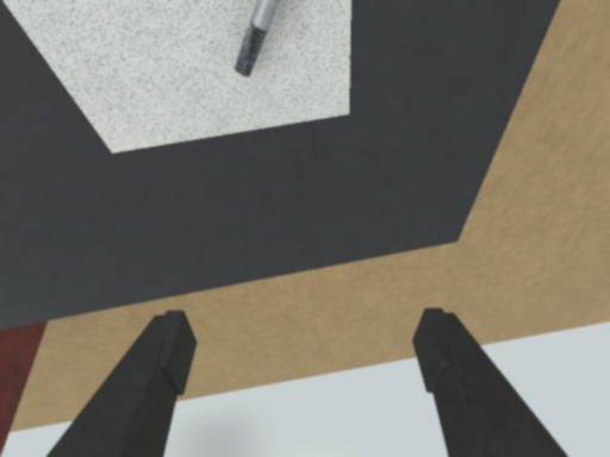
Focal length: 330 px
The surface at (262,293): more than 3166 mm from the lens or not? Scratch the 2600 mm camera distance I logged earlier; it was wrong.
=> Nope
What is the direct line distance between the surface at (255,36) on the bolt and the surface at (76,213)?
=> Straight line: 316 mm.
